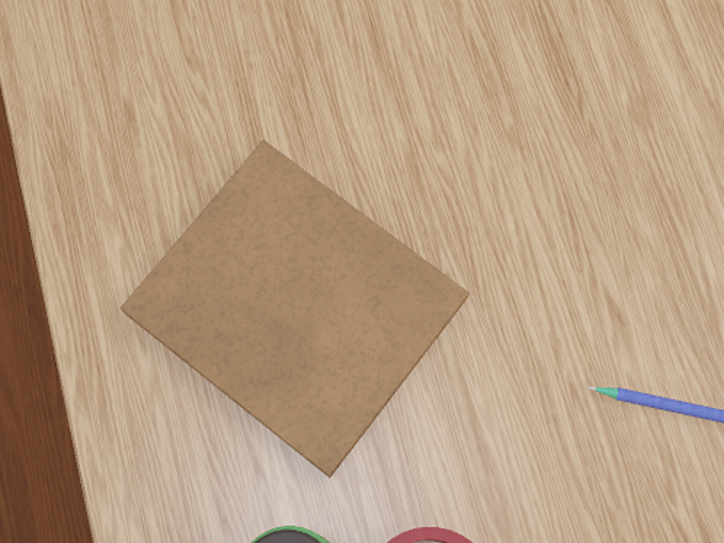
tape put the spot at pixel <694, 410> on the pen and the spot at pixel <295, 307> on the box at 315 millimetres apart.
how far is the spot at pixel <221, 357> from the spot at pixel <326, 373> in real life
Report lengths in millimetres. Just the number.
81

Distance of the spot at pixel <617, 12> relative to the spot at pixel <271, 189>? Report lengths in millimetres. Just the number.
336

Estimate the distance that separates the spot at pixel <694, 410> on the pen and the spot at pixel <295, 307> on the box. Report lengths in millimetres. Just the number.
315

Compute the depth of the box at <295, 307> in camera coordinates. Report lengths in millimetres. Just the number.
923

